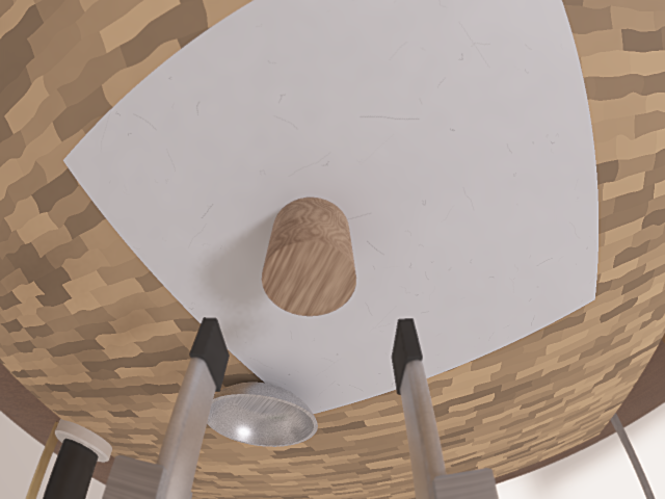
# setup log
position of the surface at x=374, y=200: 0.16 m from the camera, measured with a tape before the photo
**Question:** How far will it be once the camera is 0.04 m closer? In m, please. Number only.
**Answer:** 0.12

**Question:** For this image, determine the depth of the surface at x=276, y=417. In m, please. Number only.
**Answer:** 0.26

